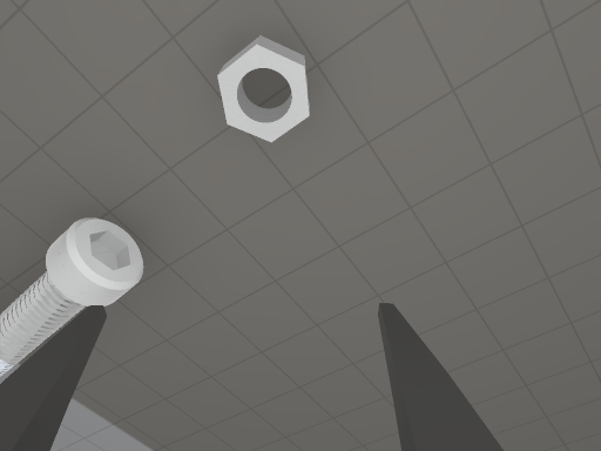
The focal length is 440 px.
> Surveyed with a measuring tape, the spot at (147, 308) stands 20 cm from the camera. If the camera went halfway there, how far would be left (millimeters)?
100
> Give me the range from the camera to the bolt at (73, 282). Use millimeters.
152
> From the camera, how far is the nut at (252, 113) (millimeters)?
142
